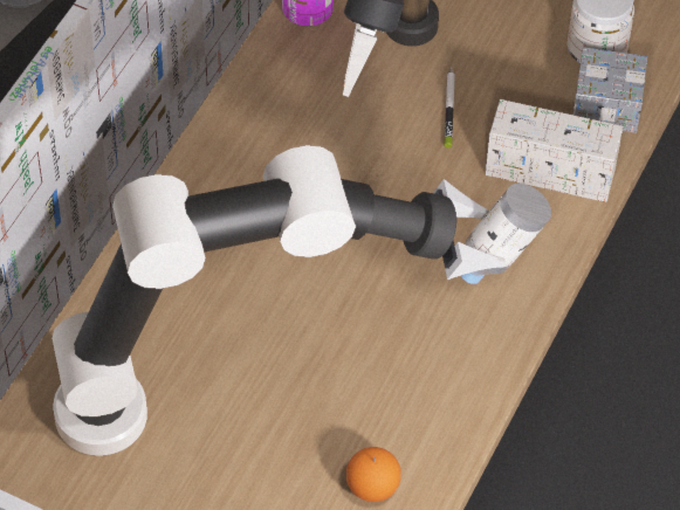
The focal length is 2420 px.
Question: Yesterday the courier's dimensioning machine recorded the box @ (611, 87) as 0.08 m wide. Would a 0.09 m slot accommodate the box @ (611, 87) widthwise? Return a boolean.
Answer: true

